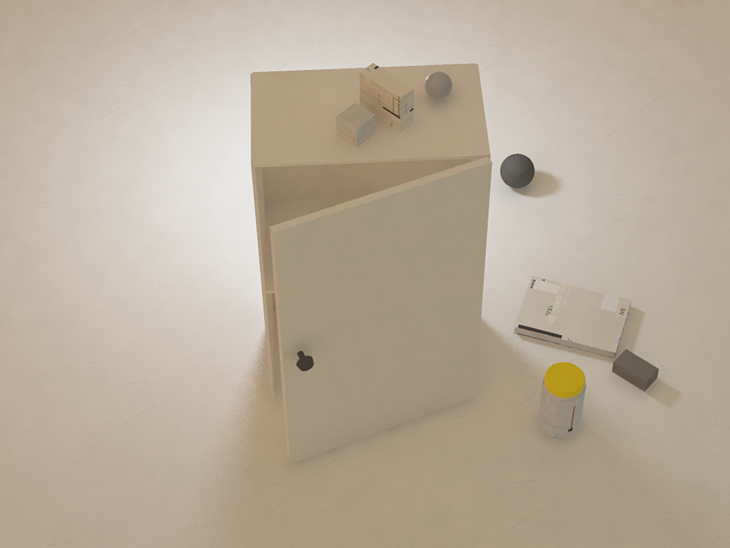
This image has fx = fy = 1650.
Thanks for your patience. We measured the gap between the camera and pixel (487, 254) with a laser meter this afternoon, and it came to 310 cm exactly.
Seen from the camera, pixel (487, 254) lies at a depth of 310 cm.
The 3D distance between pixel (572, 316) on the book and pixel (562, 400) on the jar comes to 28 cm.
